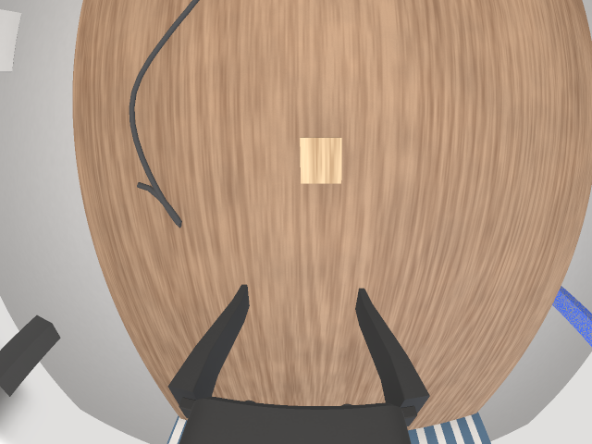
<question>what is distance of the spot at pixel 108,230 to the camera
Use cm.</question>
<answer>22.8cm</answer>
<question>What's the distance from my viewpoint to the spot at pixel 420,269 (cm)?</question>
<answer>22.1cm</answer>
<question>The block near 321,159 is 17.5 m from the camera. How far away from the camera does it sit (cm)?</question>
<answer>Roughly 17.5cm. The 17.5 m figure must have the wrong number or unit.</answer>
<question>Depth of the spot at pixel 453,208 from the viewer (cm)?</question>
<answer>19.8cm</answer>
